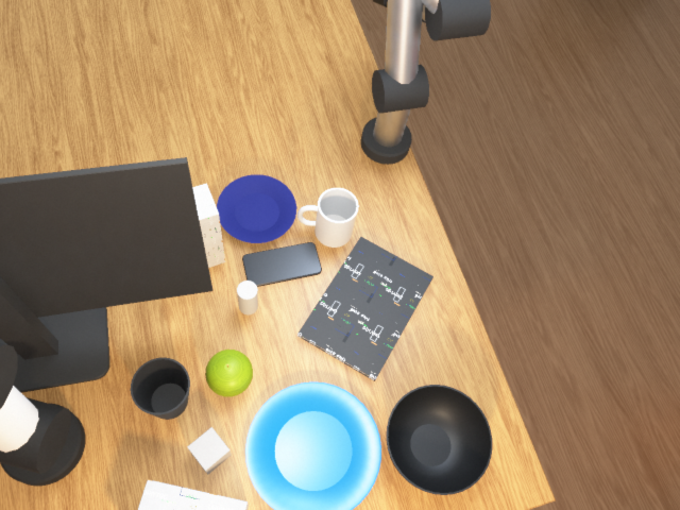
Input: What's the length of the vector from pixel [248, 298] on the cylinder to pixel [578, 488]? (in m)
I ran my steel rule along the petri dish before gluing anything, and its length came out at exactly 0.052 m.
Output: 1.345
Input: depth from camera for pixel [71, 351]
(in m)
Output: 1.111
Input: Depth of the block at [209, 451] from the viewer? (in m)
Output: 1.023
